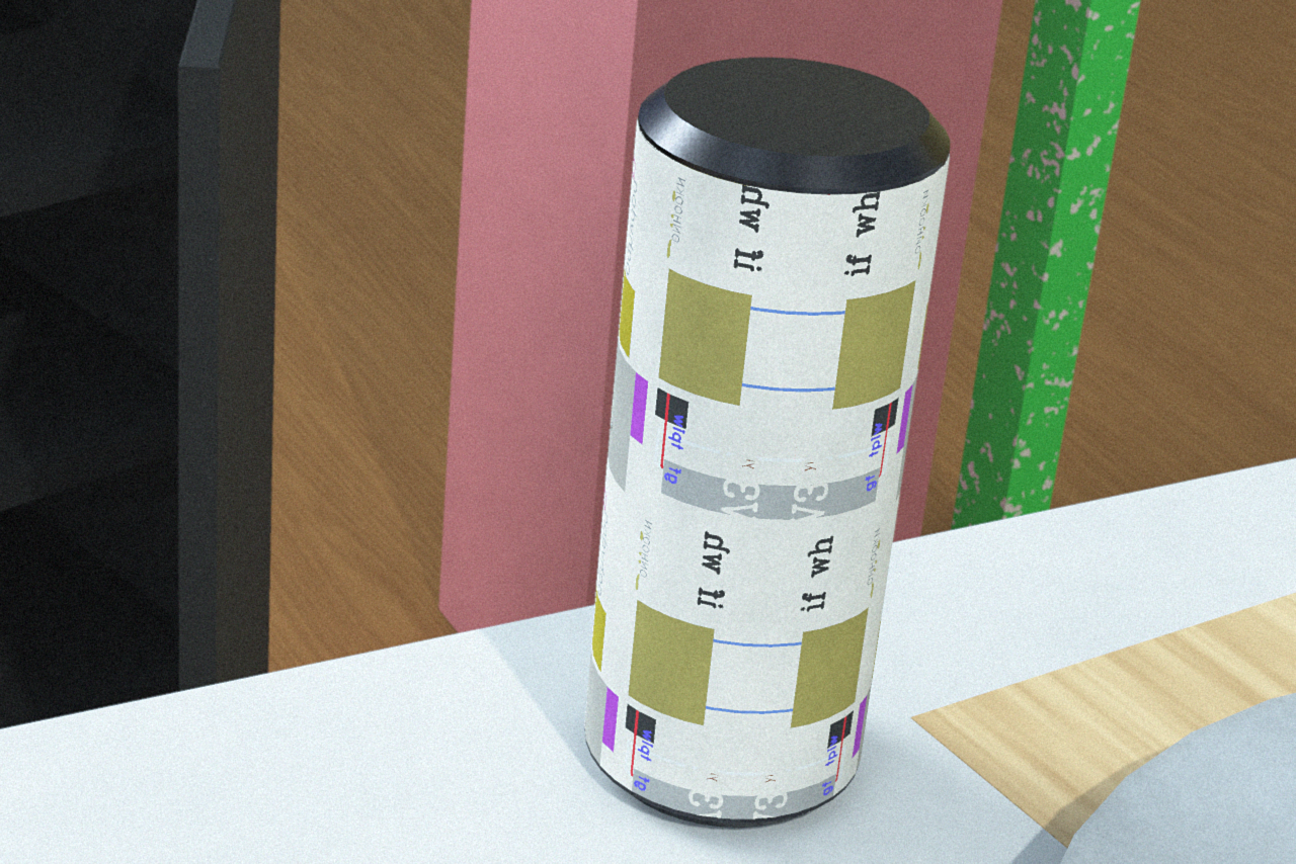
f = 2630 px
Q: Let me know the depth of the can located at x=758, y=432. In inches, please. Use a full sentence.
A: The depth of the can located at x=758, y=432 is 17.4 inches.
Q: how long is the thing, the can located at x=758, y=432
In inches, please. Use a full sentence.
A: Along its longest axis, the can located at x=758, y=432 measures 5.5 inches.
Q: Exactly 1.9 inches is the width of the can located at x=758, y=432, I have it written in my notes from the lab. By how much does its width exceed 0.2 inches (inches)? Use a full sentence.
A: That would be 1.7 inches.
